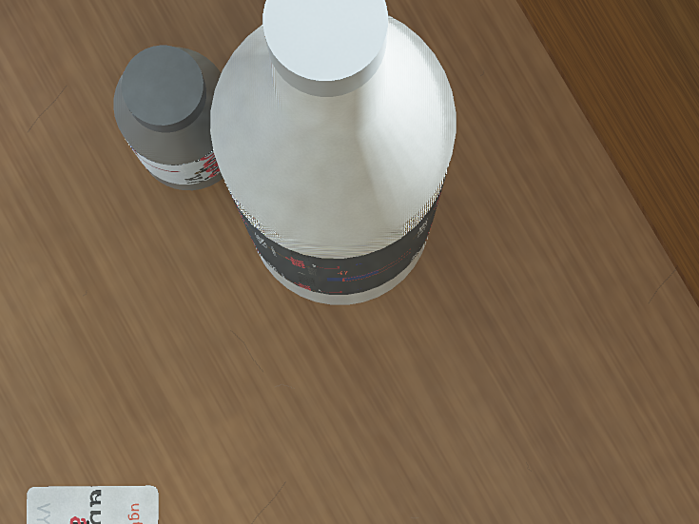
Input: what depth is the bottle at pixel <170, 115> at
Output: 23.5 inches
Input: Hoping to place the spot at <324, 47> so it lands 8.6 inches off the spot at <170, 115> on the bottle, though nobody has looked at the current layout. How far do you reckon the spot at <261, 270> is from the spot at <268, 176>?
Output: 8.2 inches
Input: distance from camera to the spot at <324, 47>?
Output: 15.4 inches
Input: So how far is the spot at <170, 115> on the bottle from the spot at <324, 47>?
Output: 8.5 inches
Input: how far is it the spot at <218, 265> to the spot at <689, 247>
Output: 11.4 inches
